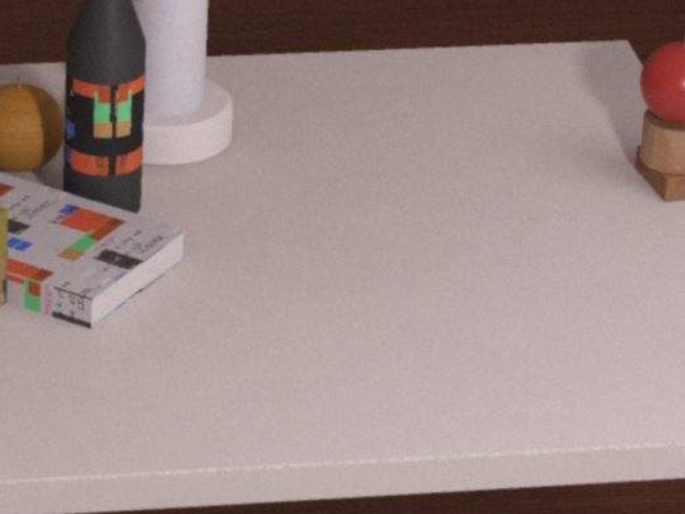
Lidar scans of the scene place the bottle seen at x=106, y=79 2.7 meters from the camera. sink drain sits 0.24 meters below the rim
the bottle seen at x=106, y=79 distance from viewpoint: 2.7 meters
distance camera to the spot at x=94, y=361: 2.59 meters
